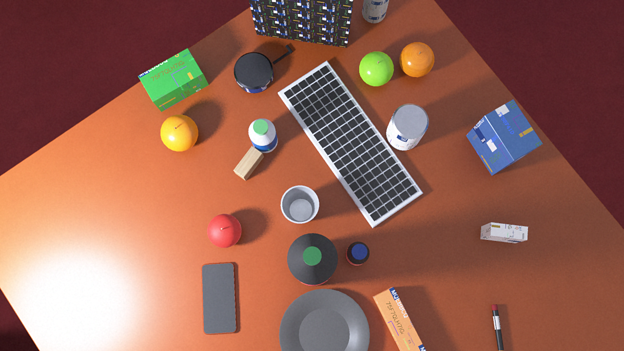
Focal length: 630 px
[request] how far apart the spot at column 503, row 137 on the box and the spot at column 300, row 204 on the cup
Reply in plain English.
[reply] It's about 43.4 cm.
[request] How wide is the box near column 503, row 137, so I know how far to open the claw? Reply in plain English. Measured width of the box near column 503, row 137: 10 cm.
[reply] 10 cm, as you mentioned.
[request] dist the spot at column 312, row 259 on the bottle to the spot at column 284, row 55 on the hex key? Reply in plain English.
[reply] Straight line: 53.9 cm.
